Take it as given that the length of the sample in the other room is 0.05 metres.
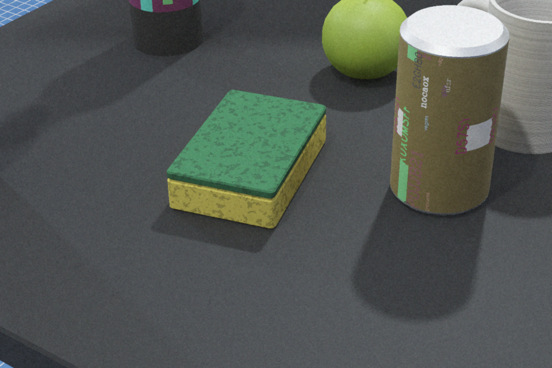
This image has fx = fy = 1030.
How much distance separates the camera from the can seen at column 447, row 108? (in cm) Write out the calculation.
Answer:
Physical span ≈ 13.3 cm
Opposite edges: (432, 214), (458, 5)
Span in the image = sqrt((458 - 432)^2 + (214 - 5)^2) = 211 px
Distance from the camera = focal length * physical span / span in the image = 1030 * 13.3 / 211 = 64.9 cm
